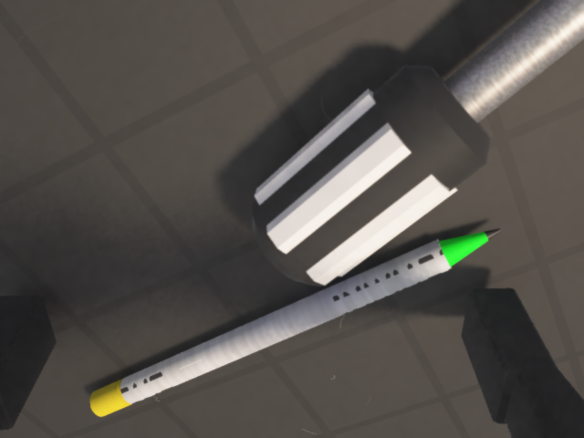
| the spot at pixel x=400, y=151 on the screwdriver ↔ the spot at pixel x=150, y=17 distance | 49 mm. |
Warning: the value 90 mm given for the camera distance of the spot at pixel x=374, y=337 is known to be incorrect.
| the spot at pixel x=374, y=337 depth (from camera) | 141 mm. |
